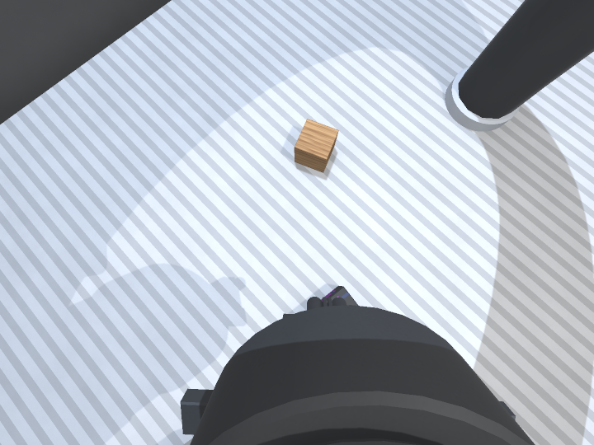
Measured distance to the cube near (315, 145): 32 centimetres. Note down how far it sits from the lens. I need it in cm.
32
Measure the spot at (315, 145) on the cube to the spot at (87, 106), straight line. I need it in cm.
32.9
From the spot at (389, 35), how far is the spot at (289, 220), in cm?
32.1
